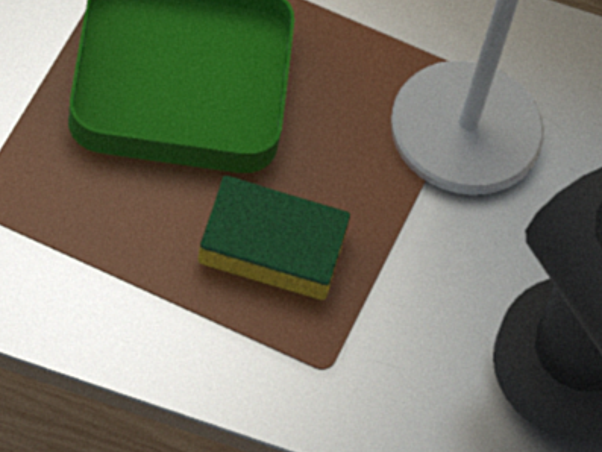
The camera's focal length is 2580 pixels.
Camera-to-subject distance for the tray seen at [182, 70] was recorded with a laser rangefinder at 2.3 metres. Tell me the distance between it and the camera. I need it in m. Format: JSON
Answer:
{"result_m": 2.3}
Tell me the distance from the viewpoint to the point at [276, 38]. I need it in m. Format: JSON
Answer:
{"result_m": 2.33}
